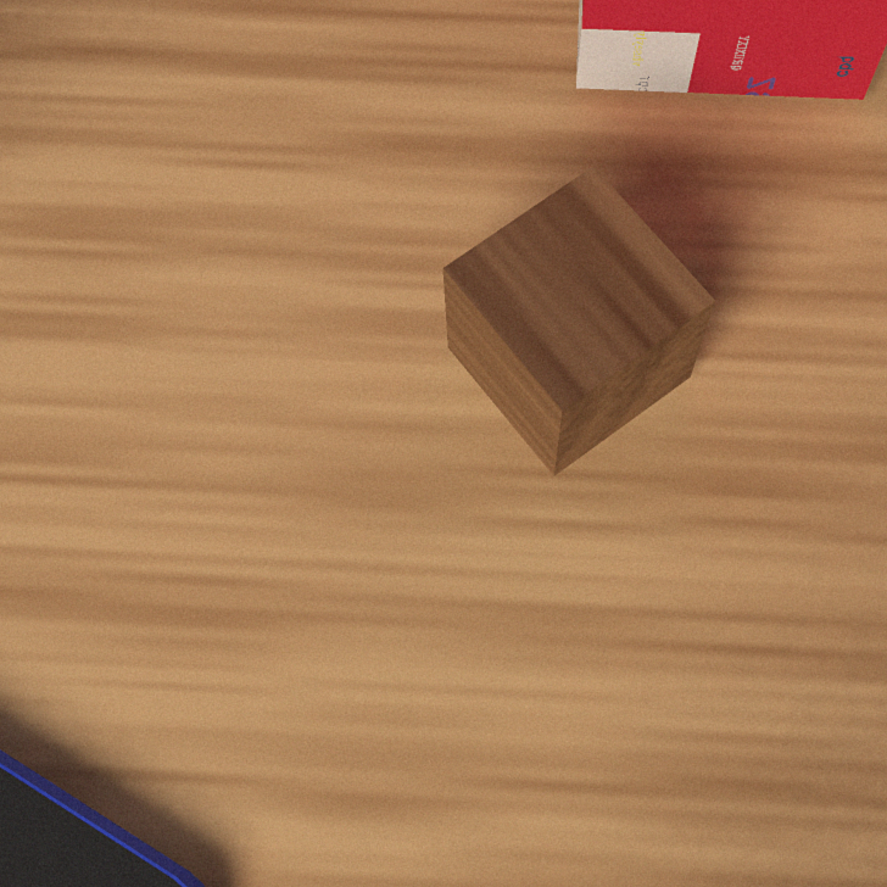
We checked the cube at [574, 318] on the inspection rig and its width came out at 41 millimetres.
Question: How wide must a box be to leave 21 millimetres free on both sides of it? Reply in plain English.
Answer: That comes to 83 millimetres.

